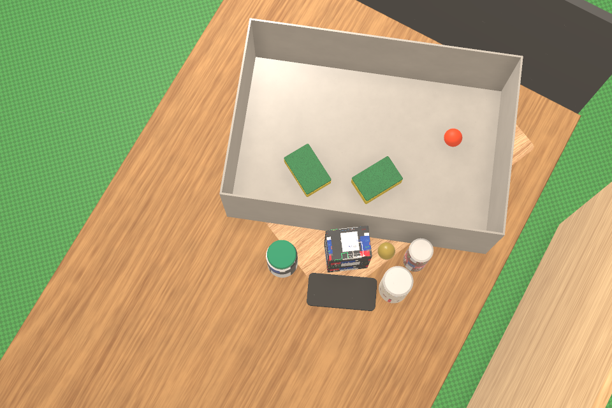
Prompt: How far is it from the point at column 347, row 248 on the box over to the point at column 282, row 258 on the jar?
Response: 0.5 feet

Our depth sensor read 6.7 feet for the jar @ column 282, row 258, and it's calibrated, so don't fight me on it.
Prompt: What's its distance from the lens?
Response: 6.7 feet

